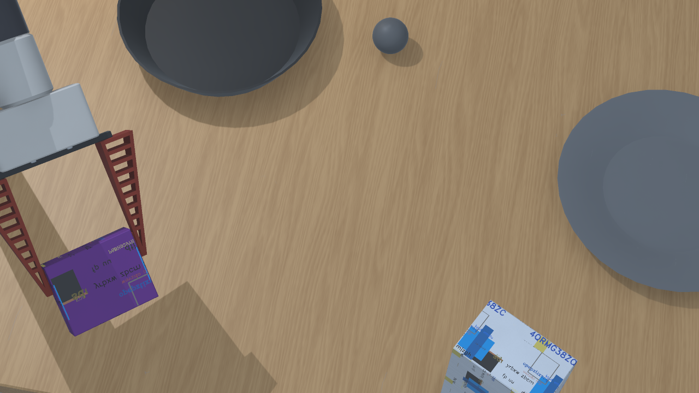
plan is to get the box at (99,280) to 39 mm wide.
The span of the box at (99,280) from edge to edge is 85 mm.
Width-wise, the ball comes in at 42 mm.
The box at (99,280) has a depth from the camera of 1051 mm.
